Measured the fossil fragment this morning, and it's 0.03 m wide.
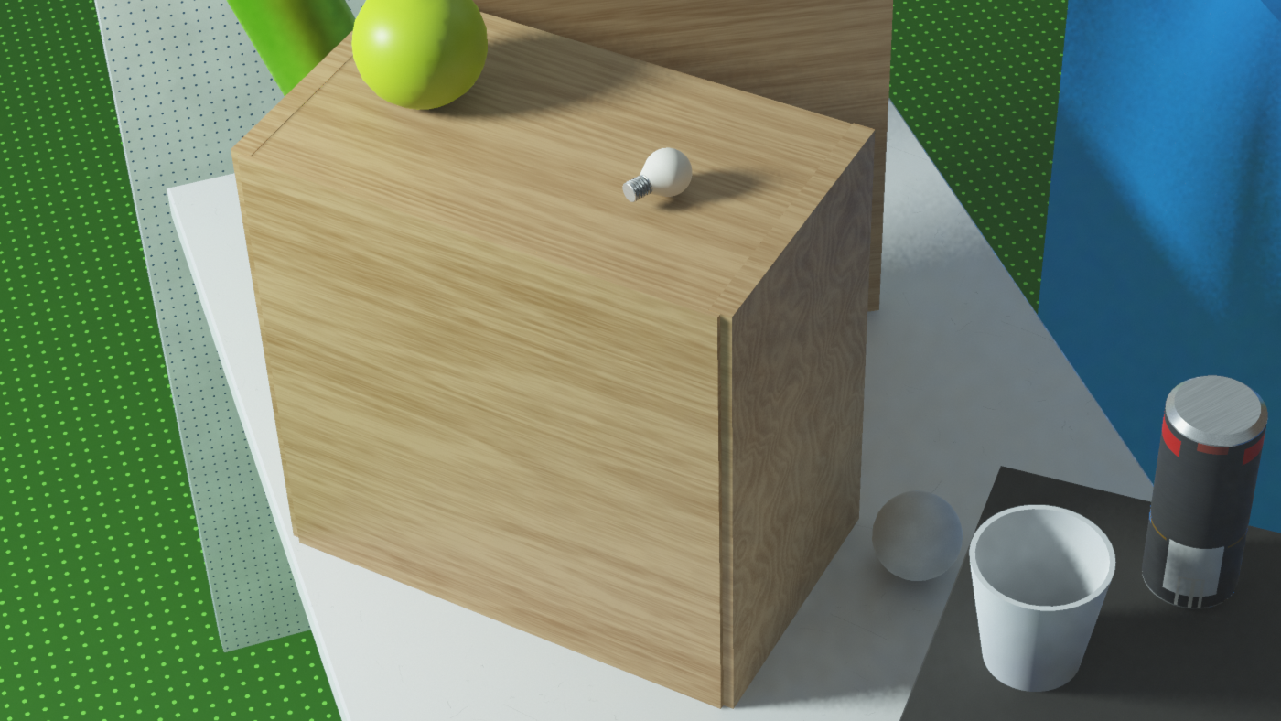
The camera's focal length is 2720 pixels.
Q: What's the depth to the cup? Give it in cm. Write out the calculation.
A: True span ≈ 6.9 cm
Edges: (972, 573), (1096, 619)
Apparent span = √((1096 − 972)² + (619 − 573)²) = 132 px
Depth = focal length × true span ÷ apparent span = 2720 × 6.9 ÷ 132 = 142.2 cm
